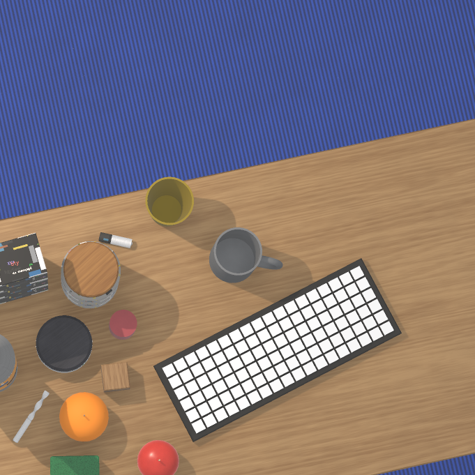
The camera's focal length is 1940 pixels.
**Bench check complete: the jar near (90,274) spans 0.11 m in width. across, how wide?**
0.11 m

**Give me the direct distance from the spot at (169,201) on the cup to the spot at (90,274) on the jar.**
0.29 m

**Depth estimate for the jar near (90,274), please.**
3.63 m

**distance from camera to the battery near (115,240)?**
3.8 m

